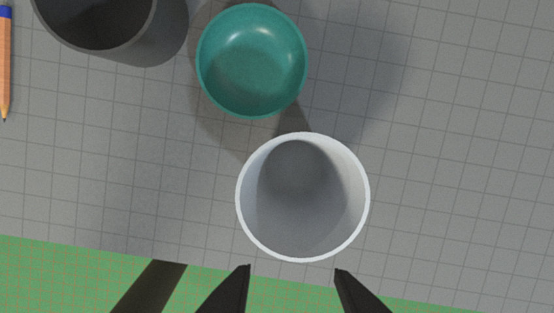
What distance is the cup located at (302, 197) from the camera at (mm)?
320 millimeters
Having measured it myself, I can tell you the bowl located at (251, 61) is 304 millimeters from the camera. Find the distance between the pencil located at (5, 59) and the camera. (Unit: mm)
301 millimeters
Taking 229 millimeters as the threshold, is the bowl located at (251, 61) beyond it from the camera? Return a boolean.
true
